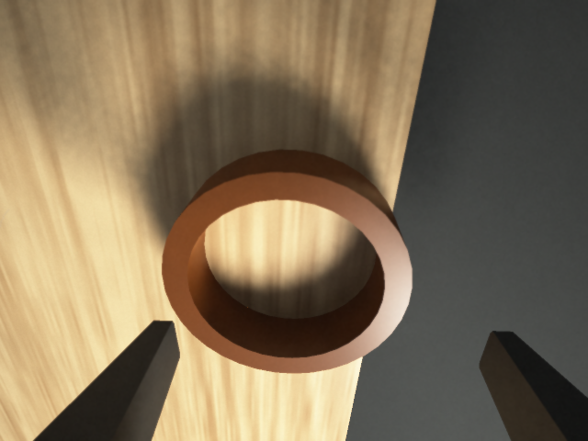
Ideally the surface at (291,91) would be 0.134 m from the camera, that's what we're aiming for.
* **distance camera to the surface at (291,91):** 0.129 m
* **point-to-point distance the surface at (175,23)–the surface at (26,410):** 0.251 m
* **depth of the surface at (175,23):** 0.121 m
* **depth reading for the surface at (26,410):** 0.231 m
